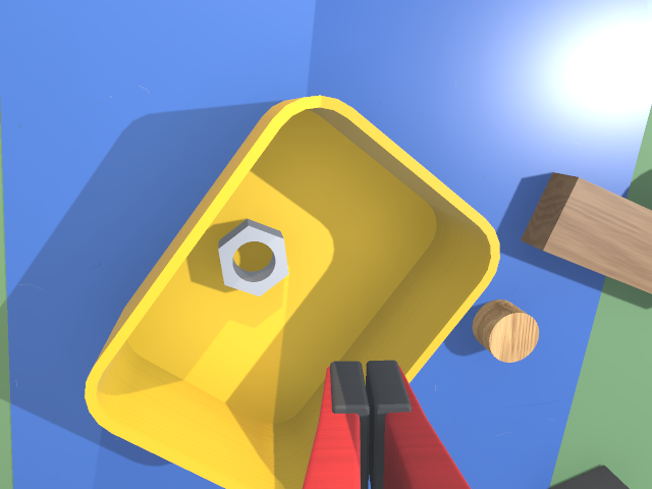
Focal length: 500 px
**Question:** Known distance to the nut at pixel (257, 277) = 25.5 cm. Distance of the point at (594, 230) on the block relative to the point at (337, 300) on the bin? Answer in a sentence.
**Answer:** The segment joining the point at (337, 300) on the bin and the point at (594, 230) on the block has a length of 14.6 cm.

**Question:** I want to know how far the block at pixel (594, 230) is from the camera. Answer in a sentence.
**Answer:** The z-distance from the camera to the block at pixel (594, 230) is 27.5 cm.

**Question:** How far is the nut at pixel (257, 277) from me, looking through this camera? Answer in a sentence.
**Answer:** The camera depth at the nut at pixel (257, 277) is 25.5 cm.

